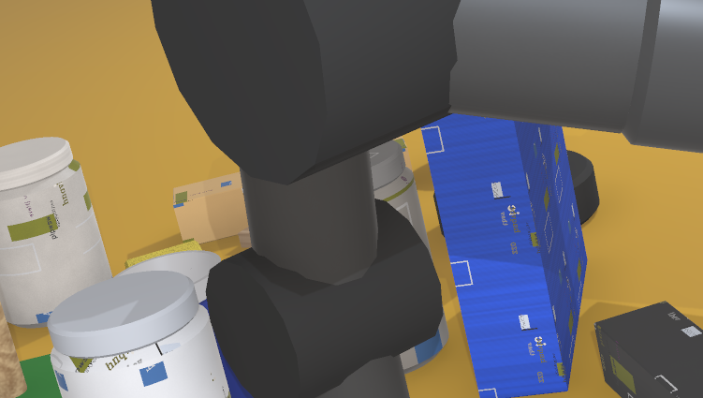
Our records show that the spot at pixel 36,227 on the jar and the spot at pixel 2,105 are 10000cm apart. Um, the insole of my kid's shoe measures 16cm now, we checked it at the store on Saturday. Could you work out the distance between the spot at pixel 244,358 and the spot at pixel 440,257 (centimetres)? 40.4cm.
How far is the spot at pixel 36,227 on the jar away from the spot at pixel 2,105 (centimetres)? About 81cm, going by the photo. Is 10000cm a typo?
